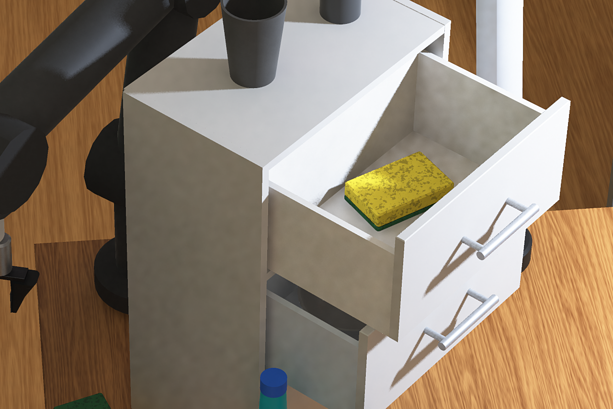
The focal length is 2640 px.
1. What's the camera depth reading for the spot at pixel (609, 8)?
5.31 metres.
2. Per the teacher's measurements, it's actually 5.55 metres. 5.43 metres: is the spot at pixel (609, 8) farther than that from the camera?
Yes.
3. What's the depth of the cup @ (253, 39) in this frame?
2.96 metres.
